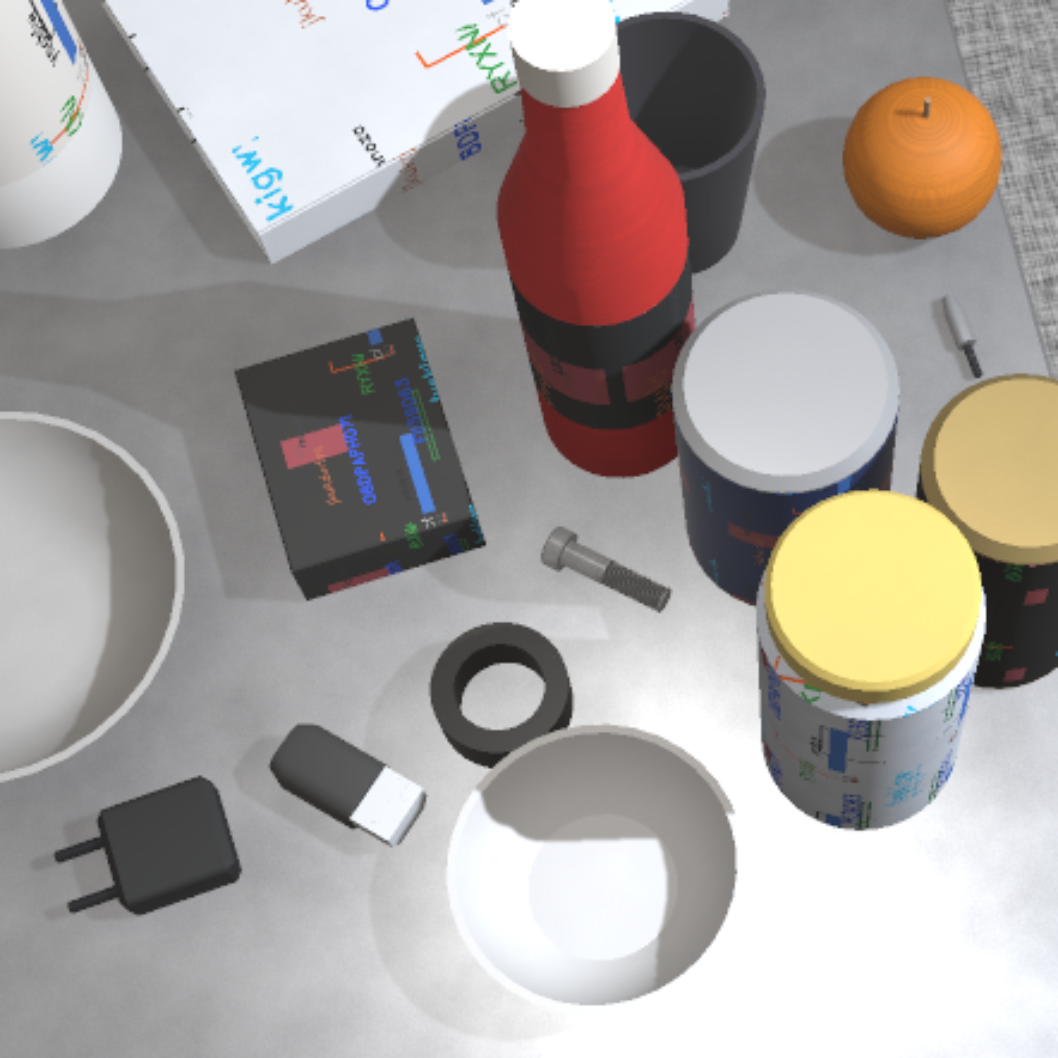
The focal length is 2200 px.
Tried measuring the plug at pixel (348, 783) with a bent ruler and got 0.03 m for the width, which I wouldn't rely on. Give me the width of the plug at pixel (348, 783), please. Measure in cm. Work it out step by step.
Depth ≈ 75.9 cm
Edge pixels: (328, 815), (365, 753)
Size in pixels = √((365 - 328)² + (815 - 753)²) = 72 px
Physical size = depth · size in pixels / focal length = 75.9 · 72 / 2200 = 2.5 cm
